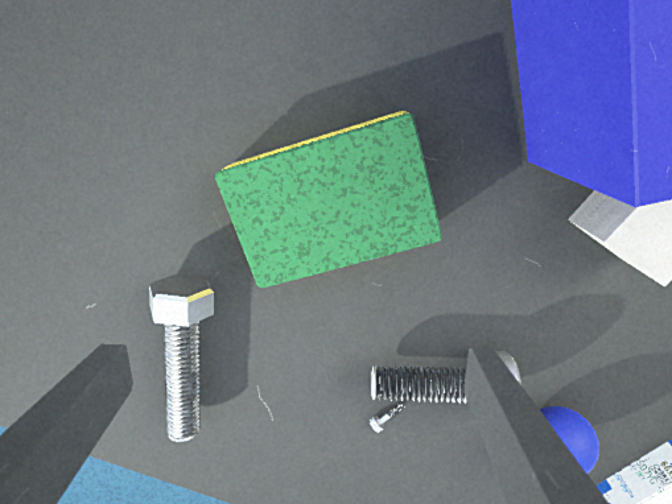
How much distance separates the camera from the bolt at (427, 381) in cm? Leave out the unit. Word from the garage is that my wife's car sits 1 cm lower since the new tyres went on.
25.4
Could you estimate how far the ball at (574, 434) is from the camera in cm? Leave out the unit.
25
